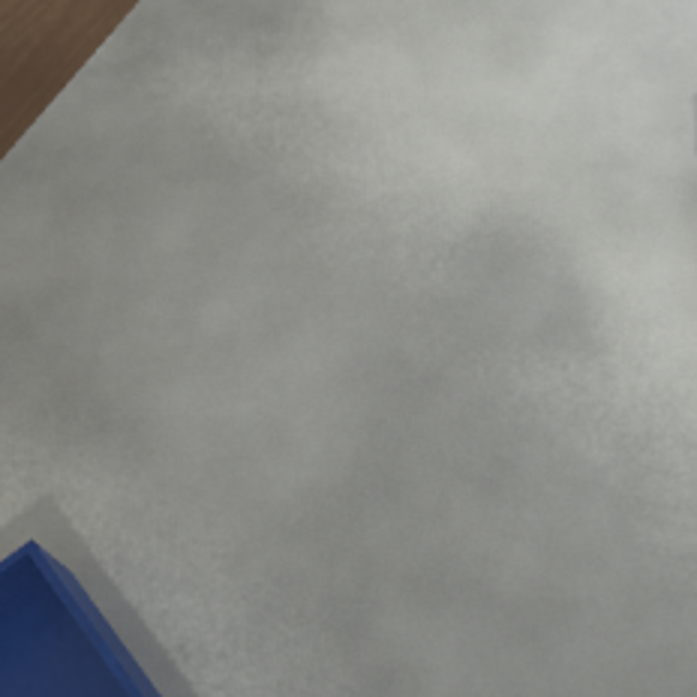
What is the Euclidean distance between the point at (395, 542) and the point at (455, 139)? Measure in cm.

Roughly 13.2 cm

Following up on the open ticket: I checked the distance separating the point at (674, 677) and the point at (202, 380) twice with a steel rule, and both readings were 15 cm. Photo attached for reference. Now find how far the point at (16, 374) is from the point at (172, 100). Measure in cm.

Roughly 10.4 cm

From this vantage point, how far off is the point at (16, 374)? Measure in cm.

Roughly 33.5 cm

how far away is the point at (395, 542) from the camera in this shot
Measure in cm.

Roughly 28.4 cm

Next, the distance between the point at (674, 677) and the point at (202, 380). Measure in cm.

15 cm

